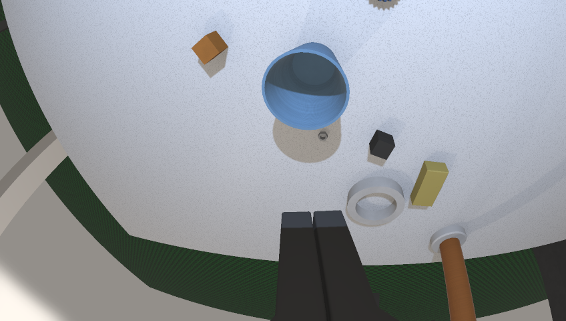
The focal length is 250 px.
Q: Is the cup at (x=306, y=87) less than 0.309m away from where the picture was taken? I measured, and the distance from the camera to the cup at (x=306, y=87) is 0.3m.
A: yes
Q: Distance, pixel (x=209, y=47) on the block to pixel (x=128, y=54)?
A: roughly 0.176m
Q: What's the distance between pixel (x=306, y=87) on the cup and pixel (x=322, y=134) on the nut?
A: roughly 0.077m
